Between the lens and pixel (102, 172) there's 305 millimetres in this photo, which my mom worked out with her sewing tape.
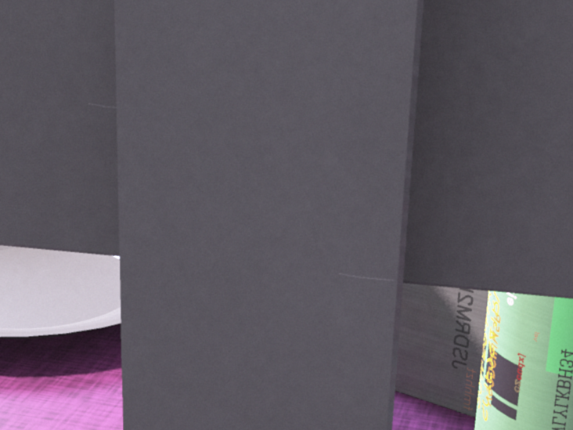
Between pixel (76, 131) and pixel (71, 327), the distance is 334 millimetres.
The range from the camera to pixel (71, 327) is 621 millimetres.
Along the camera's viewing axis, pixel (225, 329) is 278 millimetres out.
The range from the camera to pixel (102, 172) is 305 millimetres.
